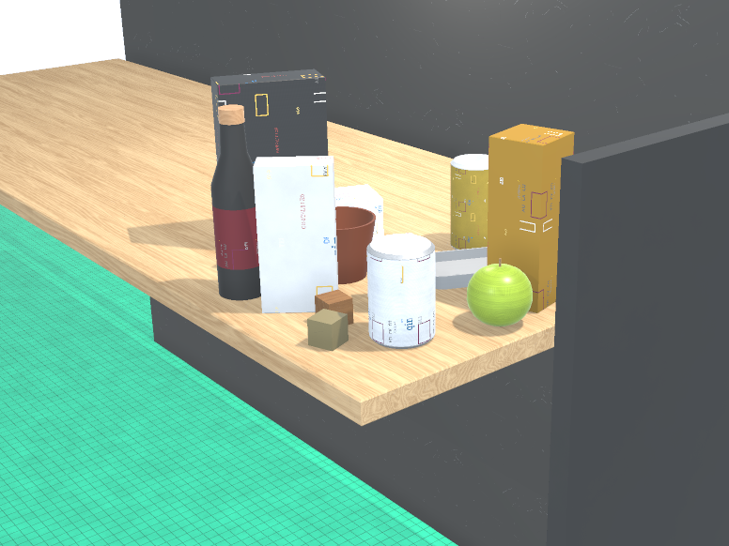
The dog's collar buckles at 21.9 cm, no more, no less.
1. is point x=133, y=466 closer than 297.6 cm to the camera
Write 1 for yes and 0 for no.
1
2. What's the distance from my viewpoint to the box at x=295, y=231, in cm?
127.9
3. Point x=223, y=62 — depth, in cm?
249.6
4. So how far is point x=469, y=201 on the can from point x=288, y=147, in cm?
25
